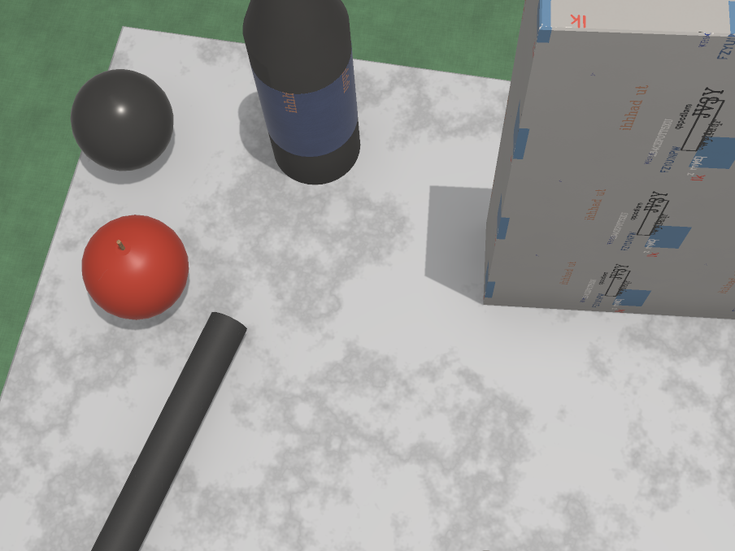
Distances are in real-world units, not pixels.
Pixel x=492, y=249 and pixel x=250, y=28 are 18 cm apart.
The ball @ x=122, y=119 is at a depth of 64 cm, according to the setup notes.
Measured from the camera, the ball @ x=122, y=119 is 64 cm away.
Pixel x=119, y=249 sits 61 cm from the camera.
